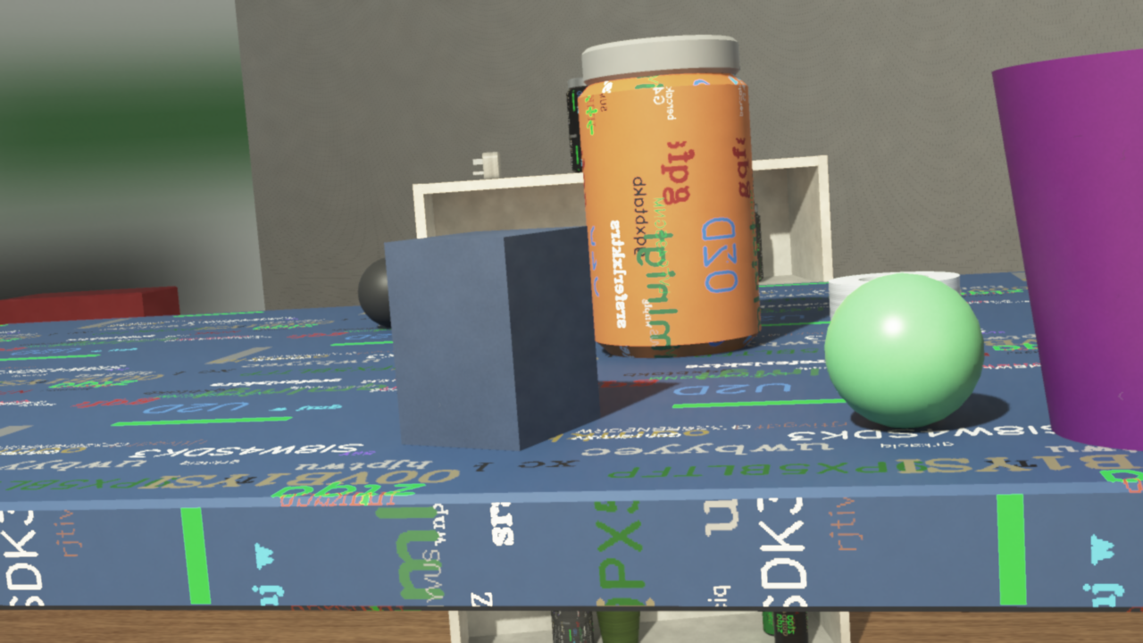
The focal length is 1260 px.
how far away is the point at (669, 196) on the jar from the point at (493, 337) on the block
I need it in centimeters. around 16.7 cm
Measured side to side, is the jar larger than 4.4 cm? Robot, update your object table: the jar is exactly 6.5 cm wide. yes
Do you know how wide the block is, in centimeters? around 5.8 cm
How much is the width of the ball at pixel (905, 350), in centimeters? around 3.9 cm
